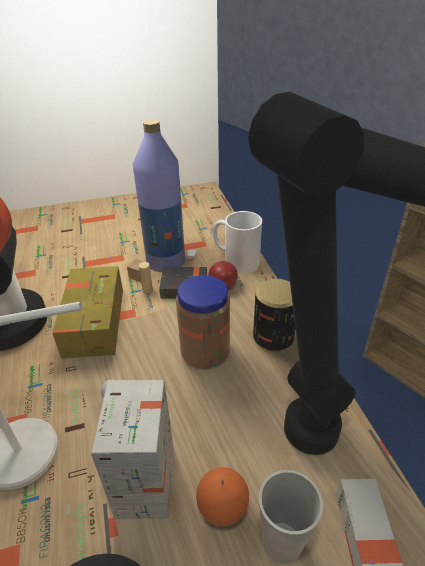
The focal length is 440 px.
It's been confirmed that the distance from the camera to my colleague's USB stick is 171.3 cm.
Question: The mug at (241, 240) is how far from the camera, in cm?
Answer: The mug at (241, 240) has a depth from the camera of 89.2 cm.

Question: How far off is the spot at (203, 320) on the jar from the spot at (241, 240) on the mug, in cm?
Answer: Measured in 3D, the distance from the spot at (241, 240) on the mug to the spot at (203, 320) on the jar is 27.6 cm.

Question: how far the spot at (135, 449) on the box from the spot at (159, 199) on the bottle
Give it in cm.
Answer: The vector from the spot at (135, 449) on the box to the spot at (159, 199) on the bottle has a length of 51.1 cm.

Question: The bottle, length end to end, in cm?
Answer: The longest visible dimension of the bottle is 30.2 cm.

